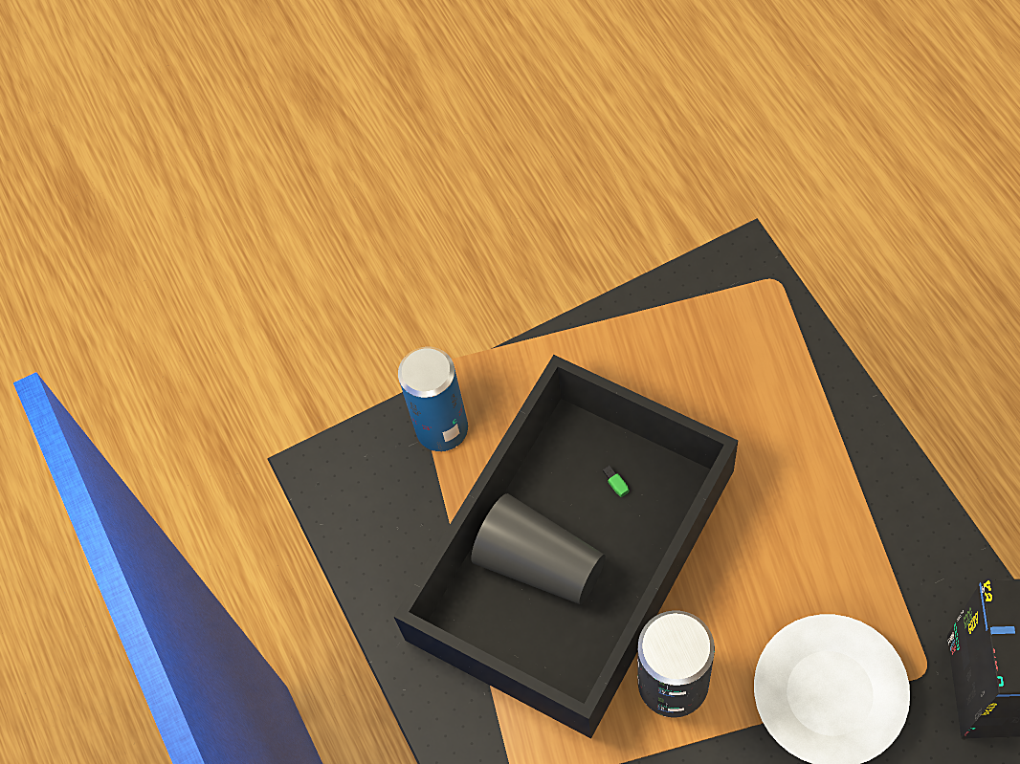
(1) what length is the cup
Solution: 0.12 m.
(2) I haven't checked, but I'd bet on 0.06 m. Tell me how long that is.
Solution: 0.12 m.
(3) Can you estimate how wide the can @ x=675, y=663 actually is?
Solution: 0.06 m.
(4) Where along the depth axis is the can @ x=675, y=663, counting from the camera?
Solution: 1.28 m.
